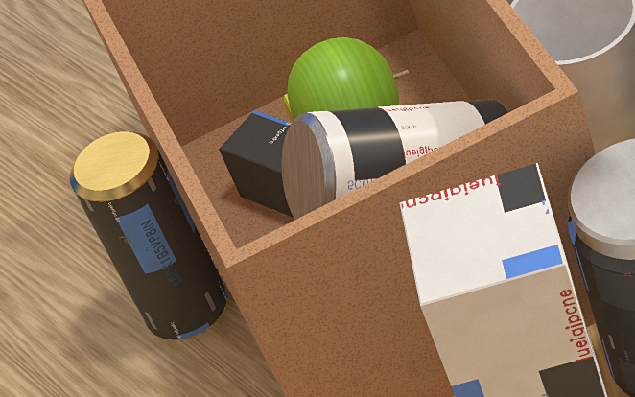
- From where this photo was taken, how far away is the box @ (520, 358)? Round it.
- 98 centimetres
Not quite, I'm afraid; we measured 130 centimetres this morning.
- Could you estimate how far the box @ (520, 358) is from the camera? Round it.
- 130 centimetres
